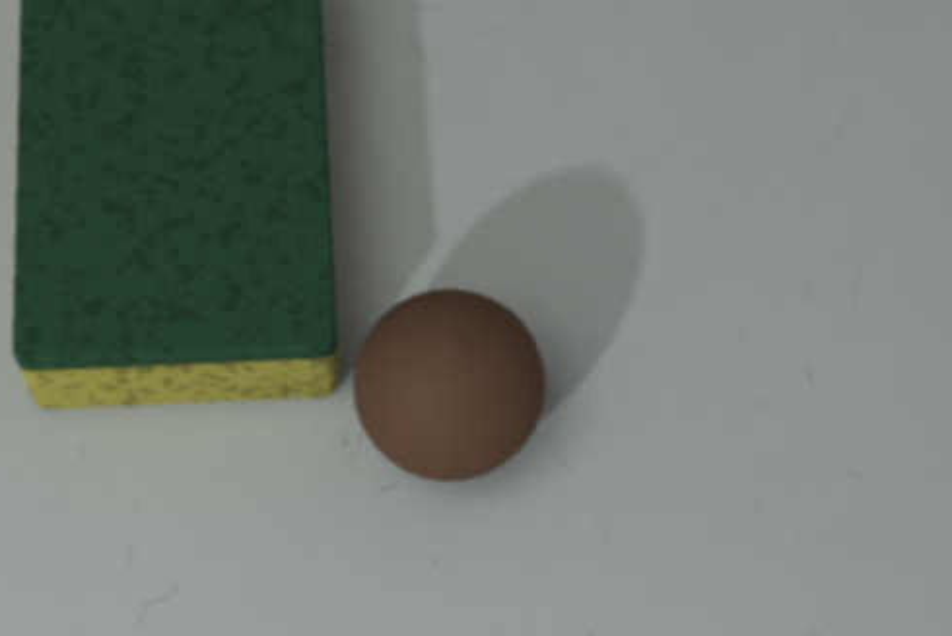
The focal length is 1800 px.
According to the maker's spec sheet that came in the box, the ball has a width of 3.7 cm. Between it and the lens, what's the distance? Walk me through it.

Actual span ≈ 3.7 cm (as stated)
Endpoints: (354, 385), (544, 385)
Apparent span = 544 - 354 = 190 px
Distance = focal length · actual span / apparent span = 1800 · 3.7 / 190 = 35.1 cm
